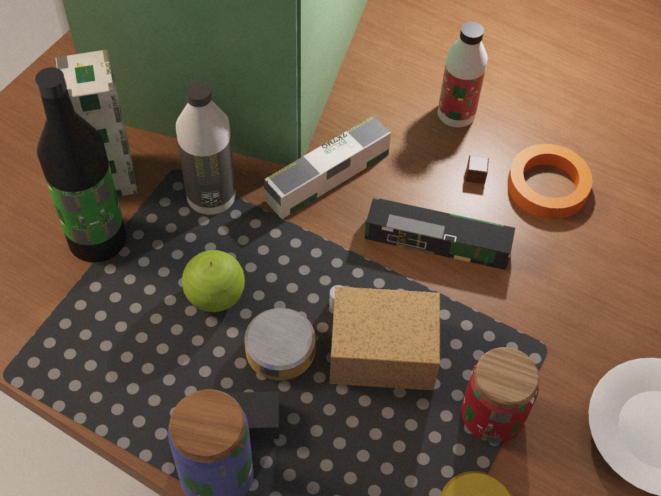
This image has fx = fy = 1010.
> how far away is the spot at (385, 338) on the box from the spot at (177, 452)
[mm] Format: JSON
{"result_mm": 282}
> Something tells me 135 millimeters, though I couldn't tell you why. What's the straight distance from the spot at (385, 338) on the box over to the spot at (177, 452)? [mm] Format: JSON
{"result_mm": 282}
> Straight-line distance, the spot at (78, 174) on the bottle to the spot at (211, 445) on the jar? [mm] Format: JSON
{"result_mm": 357}
